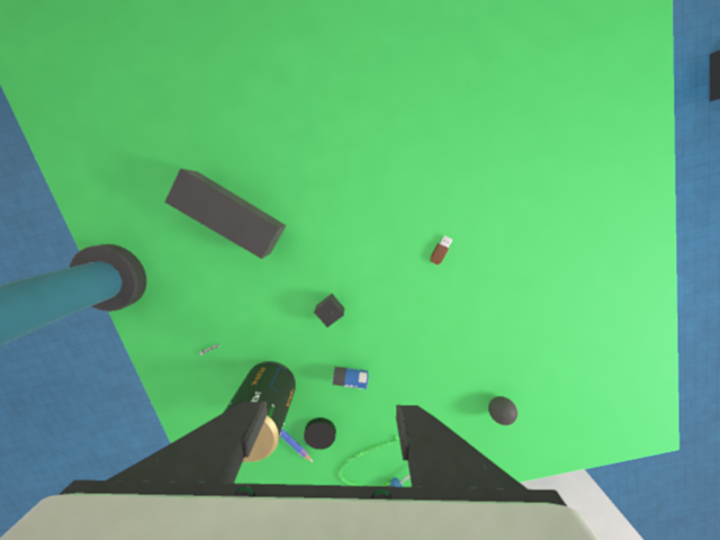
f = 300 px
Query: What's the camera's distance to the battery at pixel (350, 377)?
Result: approx. 16.7 inches
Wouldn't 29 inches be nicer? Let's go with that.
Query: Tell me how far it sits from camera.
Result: approx. 16.7 inches
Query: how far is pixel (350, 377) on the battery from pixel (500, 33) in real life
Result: approx. 18.5 inches
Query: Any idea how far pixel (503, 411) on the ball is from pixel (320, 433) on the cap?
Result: approx. 10.7 inches
